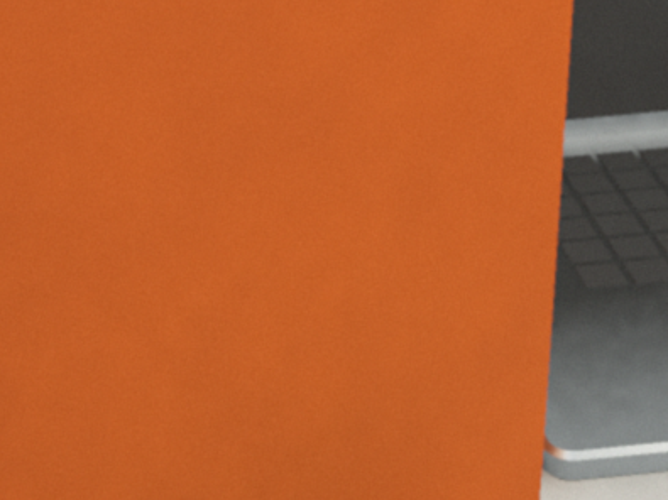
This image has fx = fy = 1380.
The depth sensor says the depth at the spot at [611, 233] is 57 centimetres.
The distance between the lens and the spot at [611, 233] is 57 centimetres.
